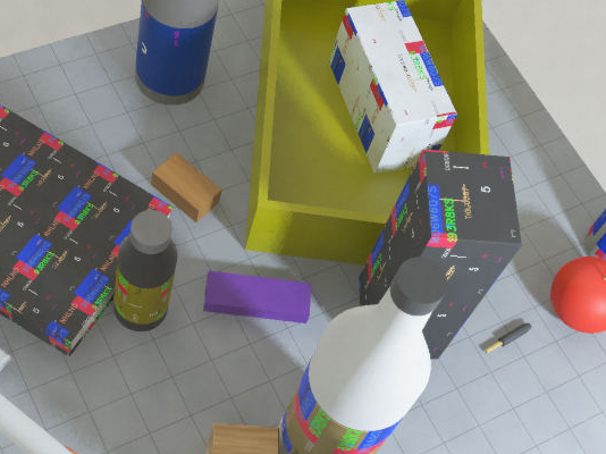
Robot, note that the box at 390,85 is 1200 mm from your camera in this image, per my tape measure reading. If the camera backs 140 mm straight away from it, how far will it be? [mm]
That comes to 1340 mm.

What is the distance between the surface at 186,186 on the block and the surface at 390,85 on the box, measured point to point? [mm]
The Euclidean distance from the surface at 186,186 on the block to the surface at 390,85 on the box measures 244 mm.

